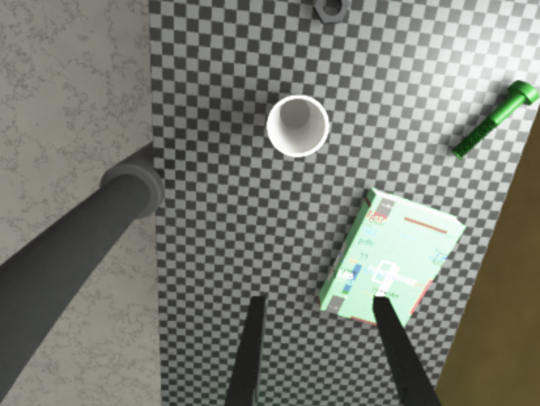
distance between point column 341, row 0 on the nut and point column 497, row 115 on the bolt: 26 cm
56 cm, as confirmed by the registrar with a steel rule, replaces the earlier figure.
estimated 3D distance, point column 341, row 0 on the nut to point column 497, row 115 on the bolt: 56 cm
